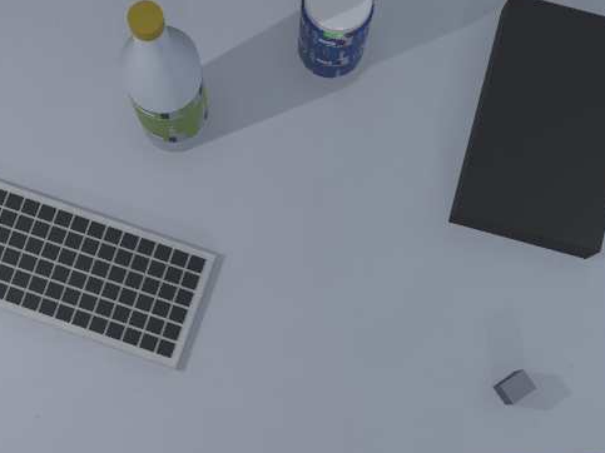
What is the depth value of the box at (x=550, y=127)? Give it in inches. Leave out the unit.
44.4
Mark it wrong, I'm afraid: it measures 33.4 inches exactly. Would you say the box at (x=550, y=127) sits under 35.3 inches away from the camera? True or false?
true
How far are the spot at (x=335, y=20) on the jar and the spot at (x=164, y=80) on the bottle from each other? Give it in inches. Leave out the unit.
5.7
